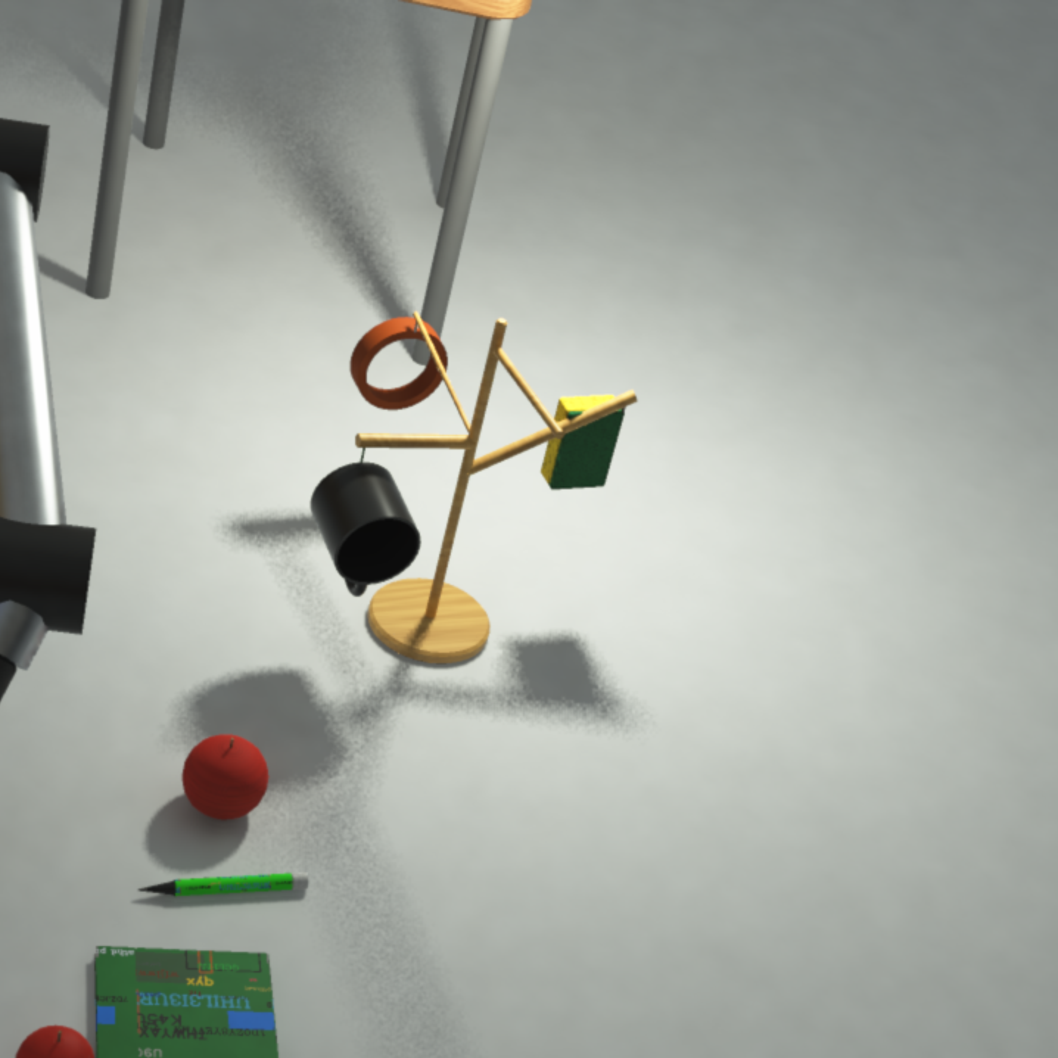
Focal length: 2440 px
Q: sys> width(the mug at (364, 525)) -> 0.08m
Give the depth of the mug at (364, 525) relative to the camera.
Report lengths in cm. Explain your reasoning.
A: Actual size = 8.0 cm (as stated)
Edges: (325, 543), (405, 505)
Apparent size = √((405 - 325)² + (543 - 505)²) = 89 px
Depth = focal length × actual size / apparent size = 2440 × 8.0 / 89 = 219.3 cm
